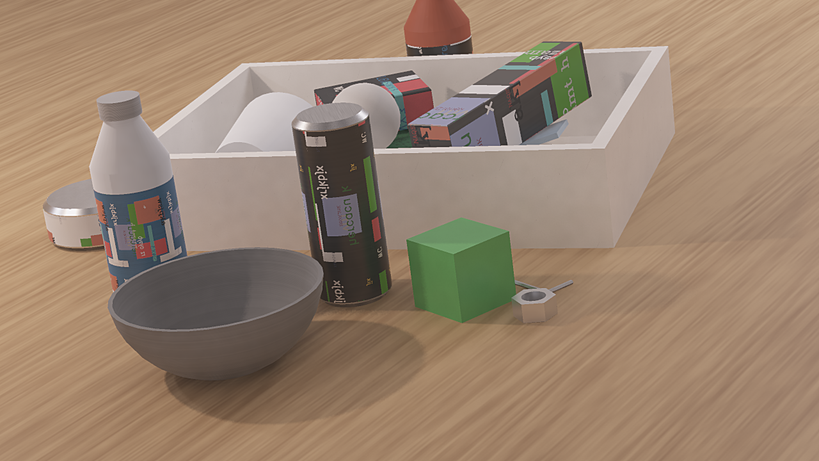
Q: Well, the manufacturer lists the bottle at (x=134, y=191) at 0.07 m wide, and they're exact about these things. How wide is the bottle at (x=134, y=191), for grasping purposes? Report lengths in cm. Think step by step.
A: Physical size = 7.0 cm (given)
No estimate is needed, so the answer is 7.0 cm.
